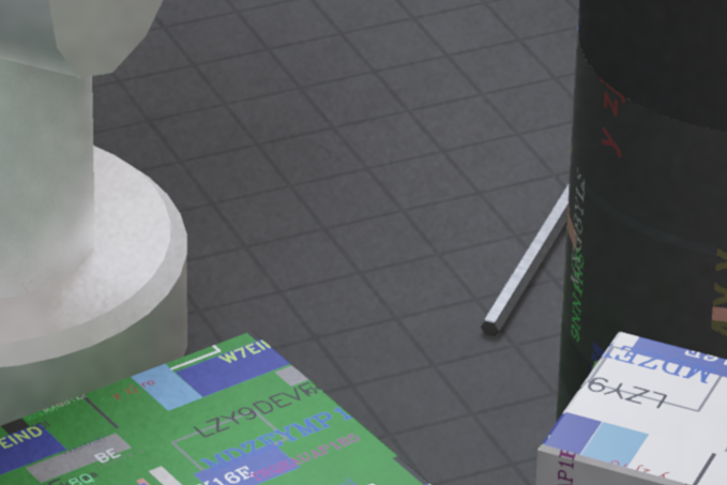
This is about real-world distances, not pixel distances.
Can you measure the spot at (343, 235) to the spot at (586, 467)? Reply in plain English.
Straight-line distance, the spot at (343, 235) to the spot at (586, 467): 37.6 centimetres.
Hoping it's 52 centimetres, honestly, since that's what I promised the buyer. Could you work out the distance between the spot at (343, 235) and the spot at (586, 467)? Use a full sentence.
From the spot at (343, 235) to the spot at (586, 467) it is 37.6 centimetres.
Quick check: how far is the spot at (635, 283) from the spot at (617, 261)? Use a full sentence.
Taking depth into account, the spot at (635, 283) and the spot at (617, 261) are 0.6 centimetres apart.
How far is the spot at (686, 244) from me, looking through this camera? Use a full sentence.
Relative to the camera, the spot at (686, 244) sits at a depth of 85.3 centimetres.
